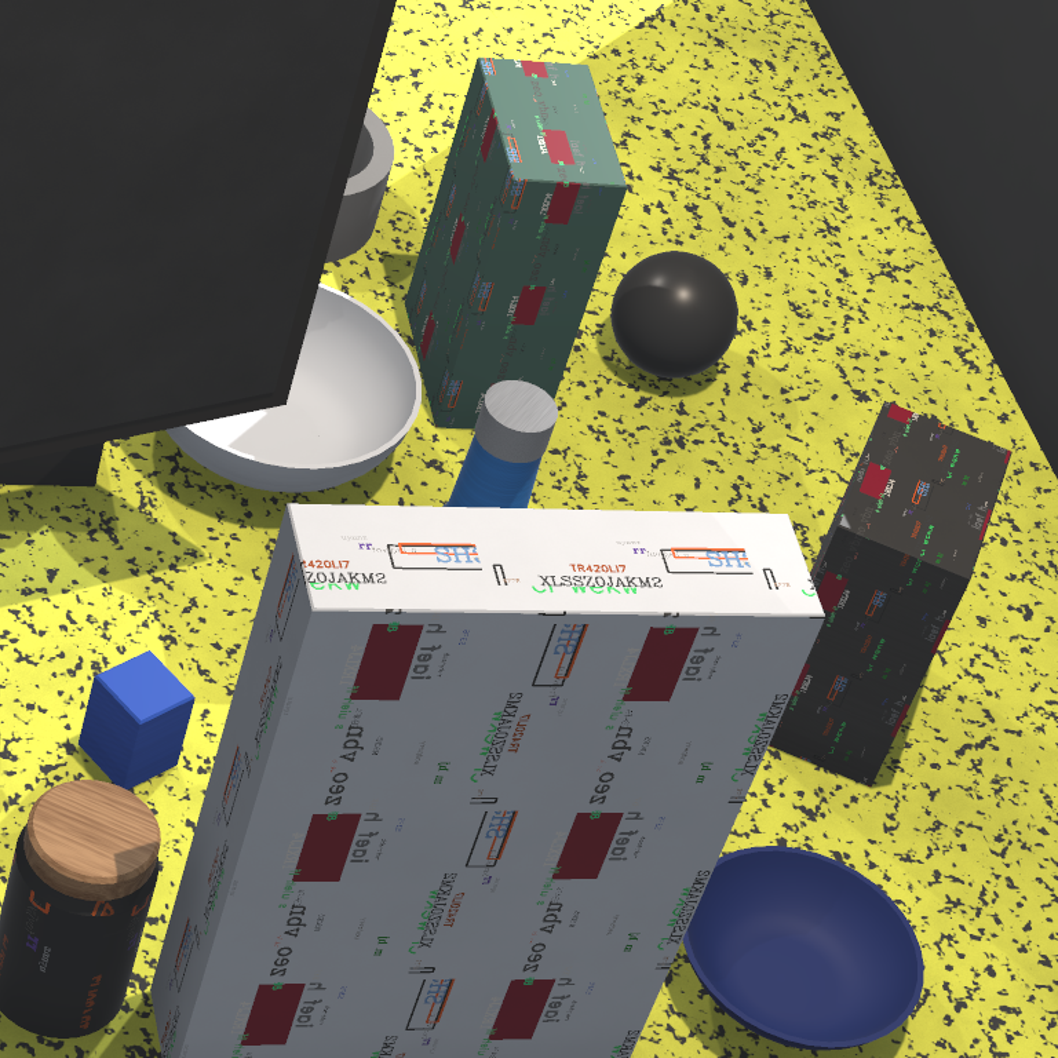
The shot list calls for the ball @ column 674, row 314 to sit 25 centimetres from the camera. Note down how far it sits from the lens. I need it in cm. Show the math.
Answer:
True span: about 6.6 cm
Edges: (613, 329), (734, 299)
Apparent span = sqrt((734 - 613)^2 + (329 - 299)^2) = 125 px
Focal length: about 3570 px
Distance = focal length * true span / apparent span = 3570 * 6.6 / 125 = 188.5 cm
